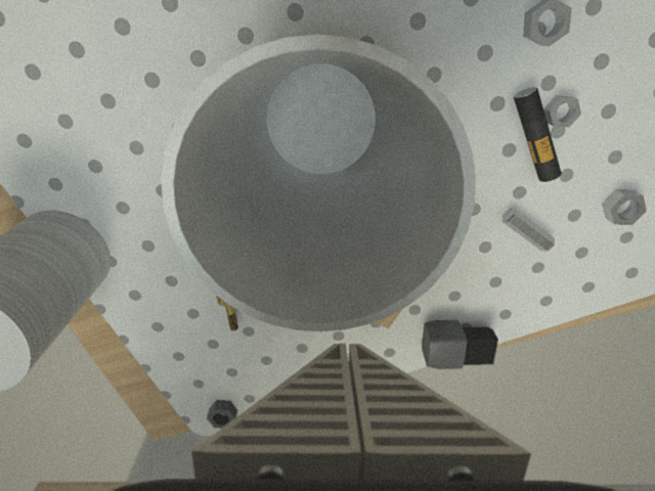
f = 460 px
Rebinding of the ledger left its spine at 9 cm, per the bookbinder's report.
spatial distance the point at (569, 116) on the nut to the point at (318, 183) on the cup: 12 cm
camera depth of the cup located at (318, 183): 22 cm
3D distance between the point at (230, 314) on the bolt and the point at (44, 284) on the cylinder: 9 cm
